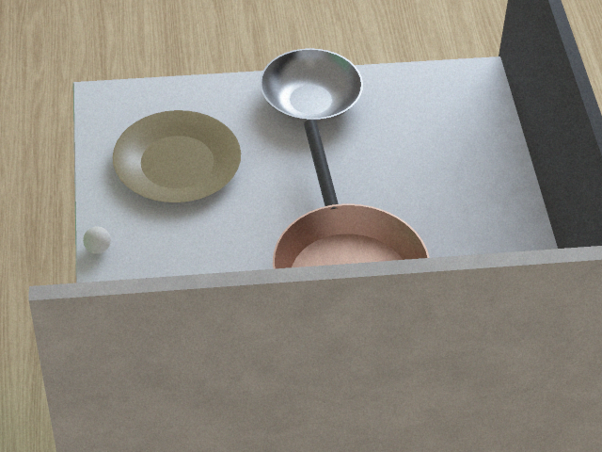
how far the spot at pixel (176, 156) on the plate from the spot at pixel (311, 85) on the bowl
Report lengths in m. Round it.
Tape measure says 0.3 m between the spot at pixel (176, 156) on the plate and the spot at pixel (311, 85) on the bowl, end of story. Measured point to point, the spot at pixel (176, 156) on the plate and the spot at pixel (311, 85) on the bowl are 0.3 m apart.
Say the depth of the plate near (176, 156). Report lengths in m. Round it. Along the camera's viewing axis, the plate near (176, 156) is 2.5 m out.
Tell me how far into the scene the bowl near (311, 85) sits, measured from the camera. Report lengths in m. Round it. In camera coordinates, the bowl near (311, 85) has a depth of 2.7 m.
